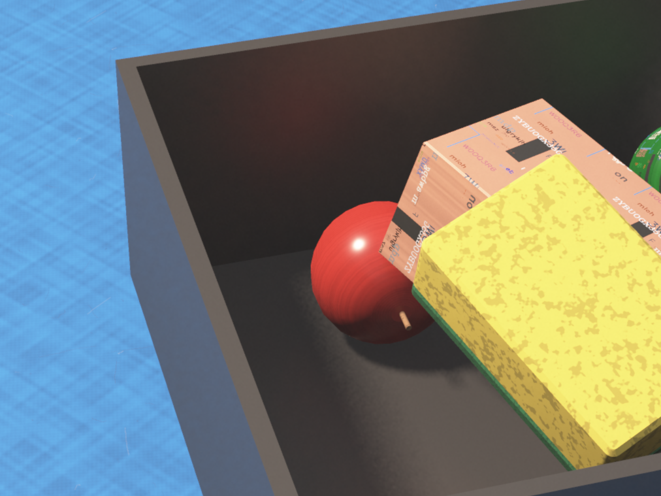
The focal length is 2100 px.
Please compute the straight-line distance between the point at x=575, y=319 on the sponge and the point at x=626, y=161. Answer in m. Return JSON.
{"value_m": 0.272}
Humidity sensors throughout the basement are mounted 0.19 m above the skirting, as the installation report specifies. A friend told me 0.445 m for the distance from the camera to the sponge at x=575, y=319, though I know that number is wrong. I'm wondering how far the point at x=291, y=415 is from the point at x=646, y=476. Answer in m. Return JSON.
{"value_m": 0.23}
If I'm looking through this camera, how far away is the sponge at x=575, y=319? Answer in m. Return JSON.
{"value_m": 0.762}
